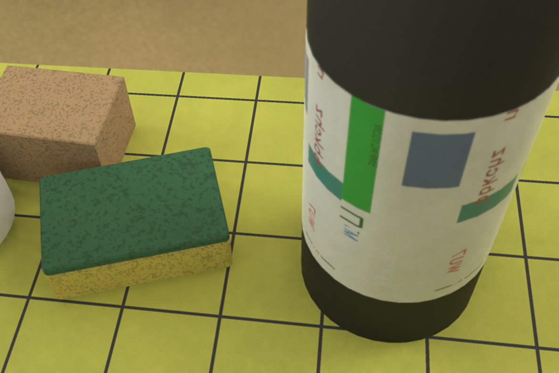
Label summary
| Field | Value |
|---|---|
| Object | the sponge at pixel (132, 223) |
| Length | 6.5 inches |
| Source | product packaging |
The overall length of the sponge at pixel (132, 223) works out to 6.5 inches.
